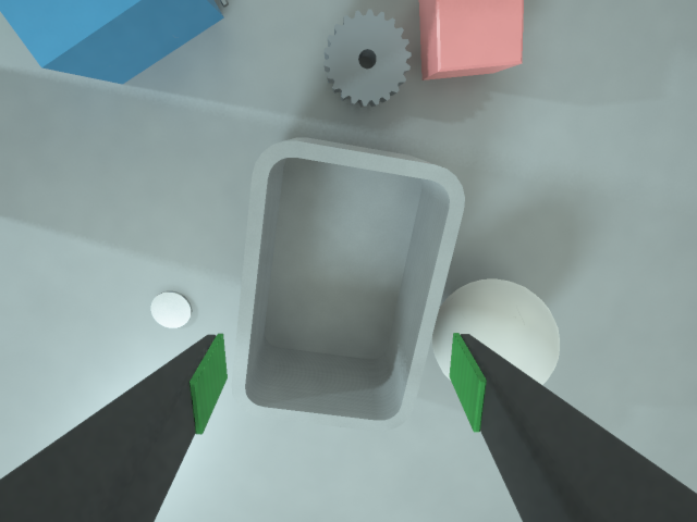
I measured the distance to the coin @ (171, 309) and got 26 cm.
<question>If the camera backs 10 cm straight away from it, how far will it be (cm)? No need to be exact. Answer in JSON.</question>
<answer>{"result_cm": 36}</answer>
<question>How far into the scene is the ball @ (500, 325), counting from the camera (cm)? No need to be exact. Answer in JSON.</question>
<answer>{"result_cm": 21}</answer>
